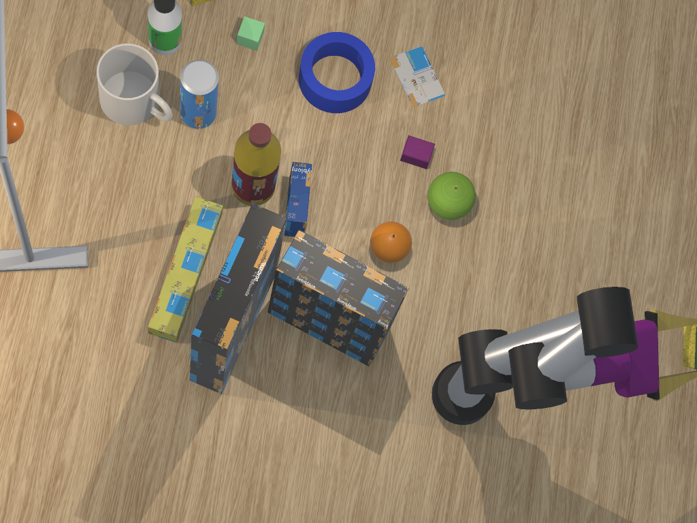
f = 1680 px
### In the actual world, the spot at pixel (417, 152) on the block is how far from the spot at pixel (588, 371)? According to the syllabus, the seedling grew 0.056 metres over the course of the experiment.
Estimated: 0.49 metres.

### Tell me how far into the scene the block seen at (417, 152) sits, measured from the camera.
About 2.43 metres from the camera.

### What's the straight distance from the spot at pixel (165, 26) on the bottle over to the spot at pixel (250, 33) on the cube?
Looks like 0.14 metres.

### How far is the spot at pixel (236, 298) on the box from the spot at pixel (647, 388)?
Around 0.54 metres, point to point.

